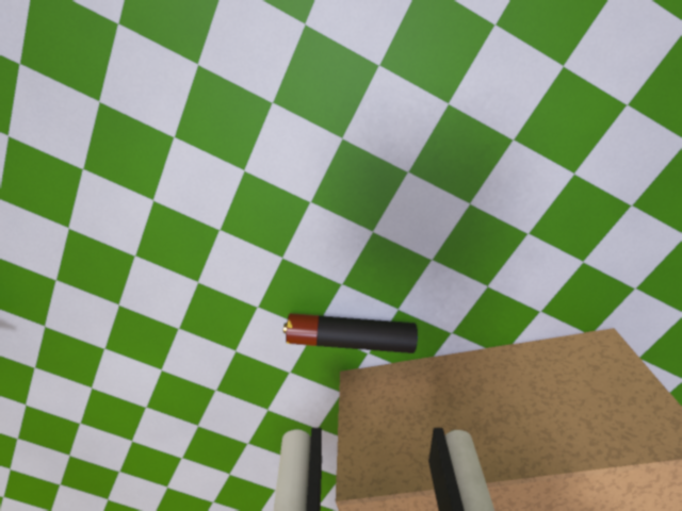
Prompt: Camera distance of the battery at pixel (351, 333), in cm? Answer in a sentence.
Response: Relative to the camera, the battery at pixel (351, 333) sits at a depth of 15 centimeters.

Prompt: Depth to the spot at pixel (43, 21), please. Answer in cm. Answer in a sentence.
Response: Relative to the camera, the spot at pixel (43, 21) sits at a depth of 11.8 centimeters.

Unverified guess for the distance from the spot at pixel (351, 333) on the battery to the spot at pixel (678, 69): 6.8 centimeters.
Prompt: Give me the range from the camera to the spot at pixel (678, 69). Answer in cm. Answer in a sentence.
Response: Measured from the camera, the spot at pixel (678, 69) is 12 centimeters away.

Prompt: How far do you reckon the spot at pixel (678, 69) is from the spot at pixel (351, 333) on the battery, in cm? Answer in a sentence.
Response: A straight line from the spot at pixel (351, 333) on the battery to the spot at pixel (678, 69) would be 11.8 centimeters long.

